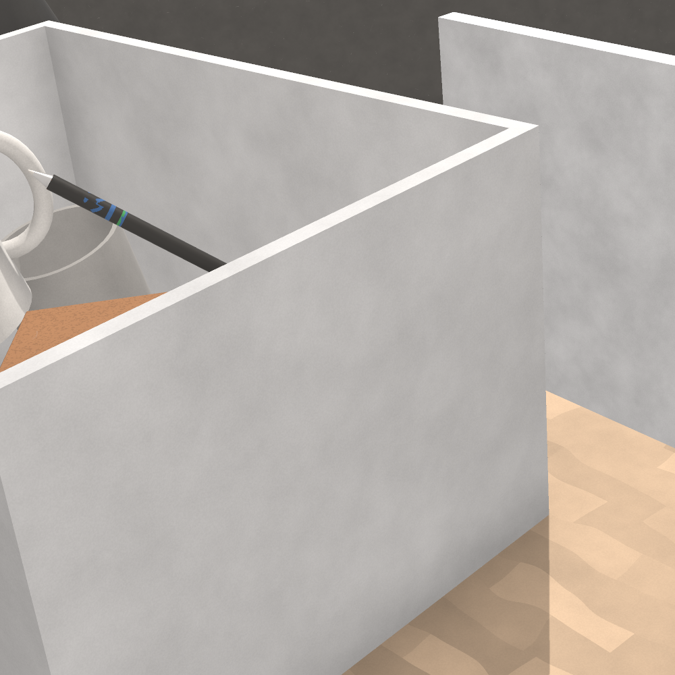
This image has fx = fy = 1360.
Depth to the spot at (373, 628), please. Around 25.3 in.
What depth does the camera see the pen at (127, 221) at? Around 26.6 in.
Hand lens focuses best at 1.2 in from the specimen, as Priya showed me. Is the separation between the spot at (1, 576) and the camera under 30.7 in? Yes.
